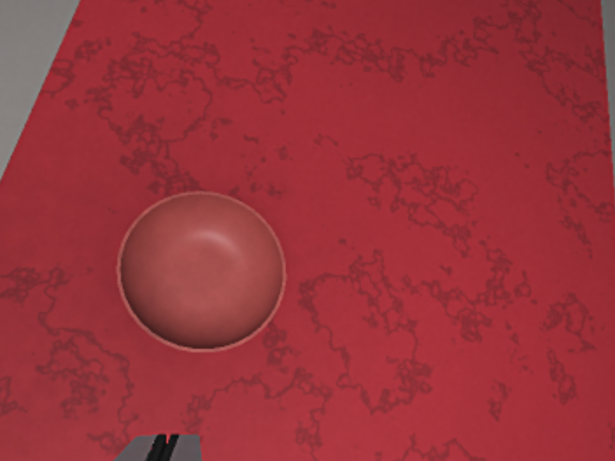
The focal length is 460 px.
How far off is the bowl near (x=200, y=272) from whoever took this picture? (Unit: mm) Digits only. 434
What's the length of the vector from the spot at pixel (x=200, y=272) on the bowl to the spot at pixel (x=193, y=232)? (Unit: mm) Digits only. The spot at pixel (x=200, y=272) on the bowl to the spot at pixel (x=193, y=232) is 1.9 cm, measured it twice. 19
